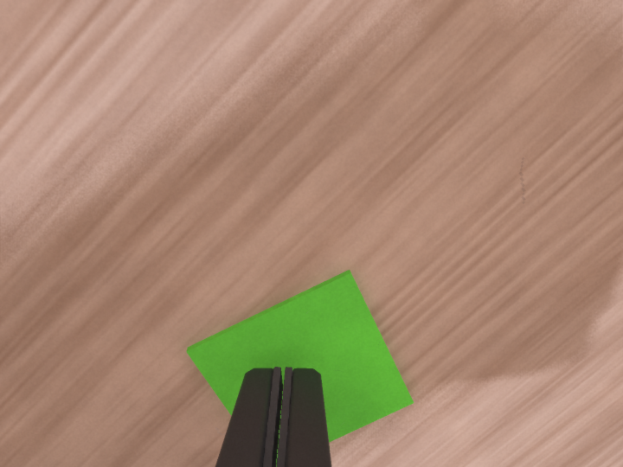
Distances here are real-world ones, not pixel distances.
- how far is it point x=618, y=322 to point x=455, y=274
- 5.4 cm.
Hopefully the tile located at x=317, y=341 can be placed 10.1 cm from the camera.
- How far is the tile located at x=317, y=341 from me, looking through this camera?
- 10.8 cm.
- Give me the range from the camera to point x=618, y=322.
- 12 cm.
